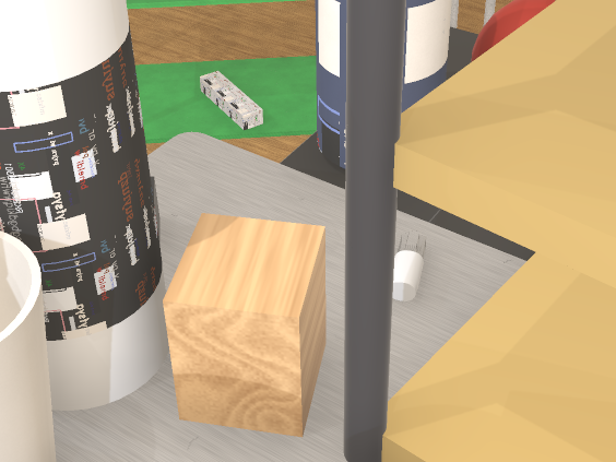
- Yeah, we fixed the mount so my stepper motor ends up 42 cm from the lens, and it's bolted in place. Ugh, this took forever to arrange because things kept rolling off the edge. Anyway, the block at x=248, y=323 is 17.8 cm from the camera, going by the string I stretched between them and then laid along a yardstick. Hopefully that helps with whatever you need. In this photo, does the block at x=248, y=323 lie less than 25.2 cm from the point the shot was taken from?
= yes
